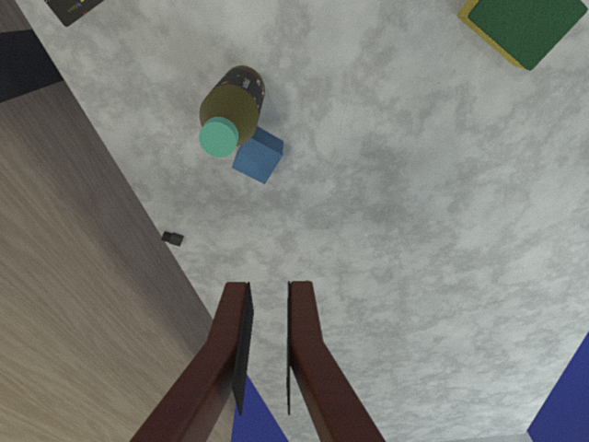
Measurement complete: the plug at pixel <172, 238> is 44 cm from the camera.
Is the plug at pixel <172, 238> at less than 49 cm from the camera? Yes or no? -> Yes.
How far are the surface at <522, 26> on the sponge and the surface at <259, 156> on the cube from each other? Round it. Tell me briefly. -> Straight line: 28 cm.
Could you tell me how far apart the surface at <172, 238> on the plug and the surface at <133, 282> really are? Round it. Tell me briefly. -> Straight line: 41 cm.
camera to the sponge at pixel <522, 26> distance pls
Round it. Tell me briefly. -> Depth: 28 cm.
